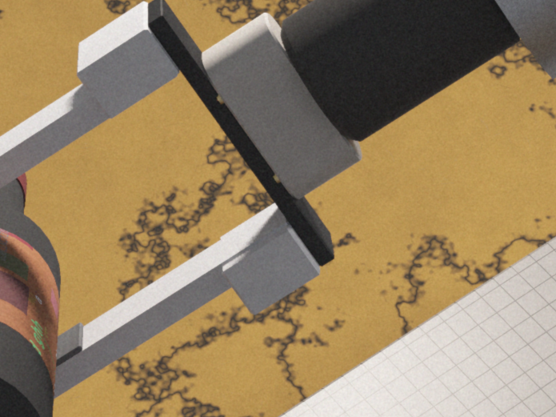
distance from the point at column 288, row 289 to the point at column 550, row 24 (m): 0.13
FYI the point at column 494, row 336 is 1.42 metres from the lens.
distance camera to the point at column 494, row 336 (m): 1.42
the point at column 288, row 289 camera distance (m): 0.97
